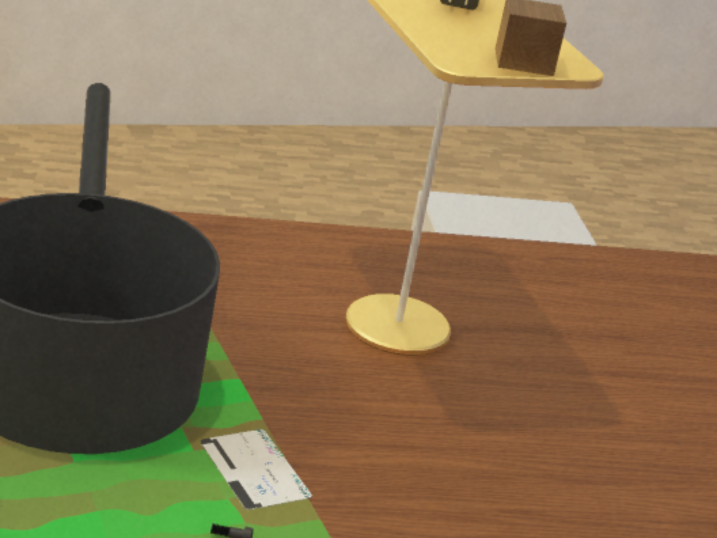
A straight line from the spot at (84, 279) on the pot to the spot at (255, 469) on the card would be 243 mm long.
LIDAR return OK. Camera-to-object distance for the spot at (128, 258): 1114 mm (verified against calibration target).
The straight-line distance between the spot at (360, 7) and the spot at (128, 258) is 2576 mm.
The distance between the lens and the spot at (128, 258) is 1114 mm.
